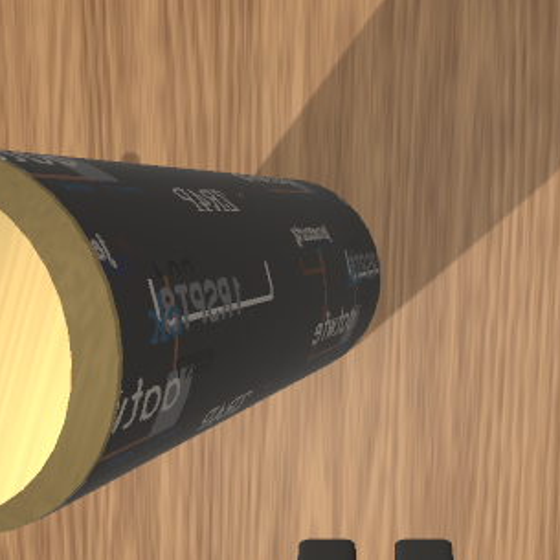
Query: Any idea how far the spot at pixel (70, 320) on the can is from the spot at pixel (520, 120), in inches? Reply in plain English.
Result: Around 5.7 in.
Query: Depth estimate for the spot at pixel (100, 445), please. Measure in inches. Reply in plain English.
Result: Maybe 4.3 in.
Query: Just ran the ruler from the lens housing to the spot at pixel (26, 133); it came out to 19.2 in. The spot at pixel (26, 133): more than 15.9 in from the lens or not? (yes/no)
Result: Yes
